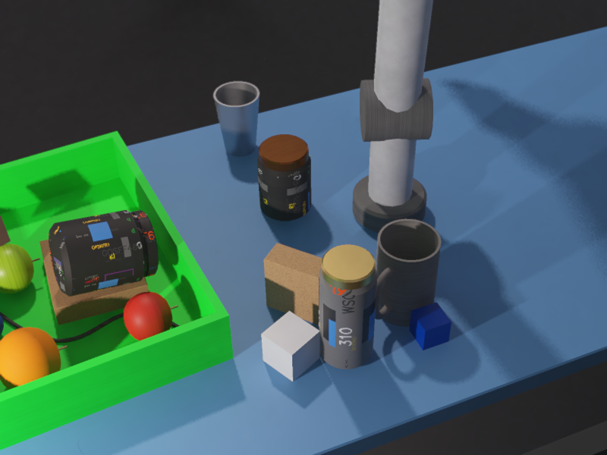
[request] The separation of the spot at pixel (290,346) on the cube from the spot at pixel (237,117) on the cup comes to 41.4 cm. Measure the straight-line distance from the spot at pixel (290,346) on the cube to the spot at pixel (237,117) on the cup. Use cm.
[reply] 41.4 cm
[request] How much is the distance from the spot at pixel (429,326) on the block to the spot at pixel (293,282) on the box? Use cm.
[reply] approx. 16.9 cm
